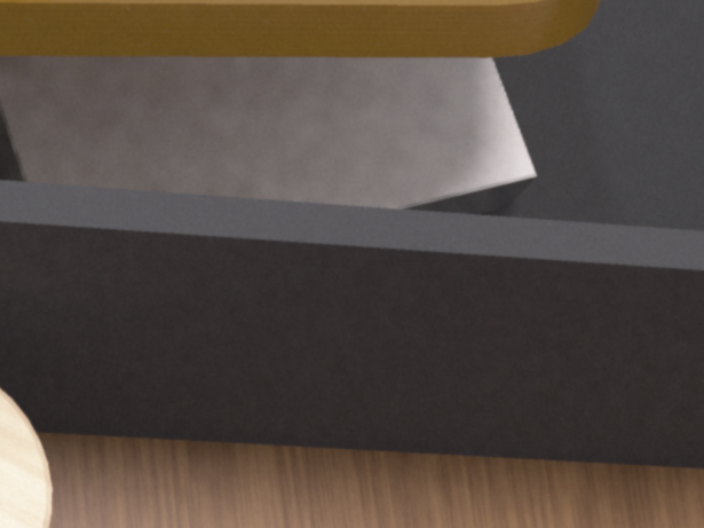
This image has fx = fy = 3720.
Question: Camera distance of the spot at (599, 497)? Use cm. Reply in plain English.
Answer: The spot at (599, 497) sits 115.2 cm from the camera.

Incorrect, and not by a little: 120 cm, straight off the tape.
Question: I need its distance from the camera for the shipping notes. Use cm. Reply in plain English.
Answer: In camera coordinates, the spot at (599, 497) has a depth of 120 cm.

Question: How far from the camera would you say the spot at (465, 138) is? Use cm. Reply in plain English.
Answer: Along the camera's viewing axis, the spot at (465, 138) is 119.1 cm out.

